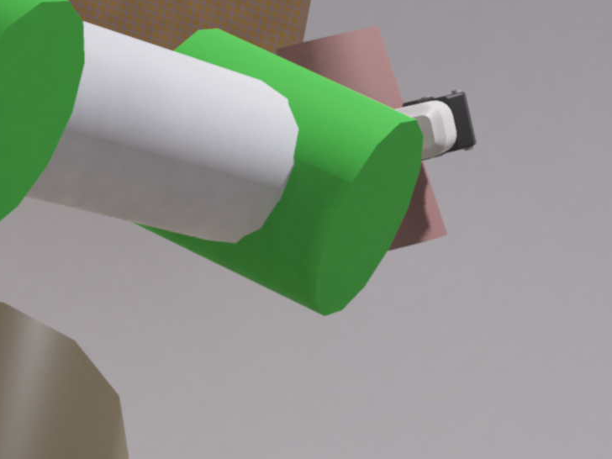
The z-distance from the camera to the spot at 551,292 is 3.069 m.
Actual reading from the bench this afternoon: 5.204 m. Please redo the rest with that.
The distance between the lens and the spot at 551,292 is 5.204 m.
